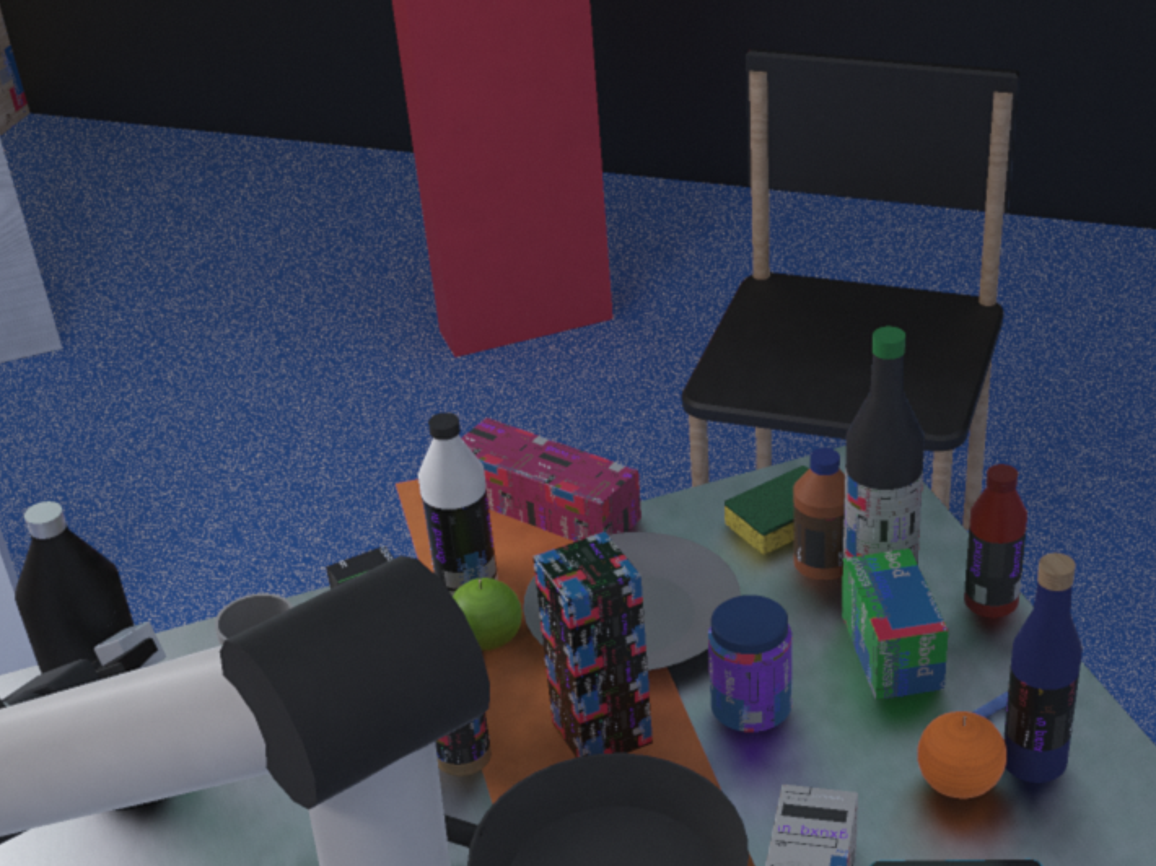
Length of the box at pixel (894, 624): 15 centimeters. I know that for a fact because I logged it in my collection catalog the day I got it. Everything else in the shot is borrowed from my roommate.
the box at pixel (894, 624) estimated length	15 centimeters
